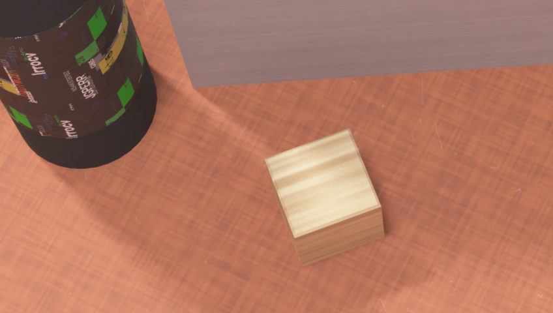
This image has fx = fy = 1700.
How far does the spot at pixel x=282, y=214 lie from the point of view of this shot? ~85.1 cm
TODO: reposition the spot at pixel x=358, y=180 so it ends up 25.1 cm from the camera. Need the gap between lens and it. ~82 cm
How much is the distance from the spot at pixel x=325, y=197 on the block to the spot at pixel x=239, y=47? ~9.3 cm
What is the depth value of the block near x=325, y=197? ~81.8 cm
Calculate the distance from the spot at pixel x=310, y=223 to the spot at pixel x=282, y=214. ~4 cm
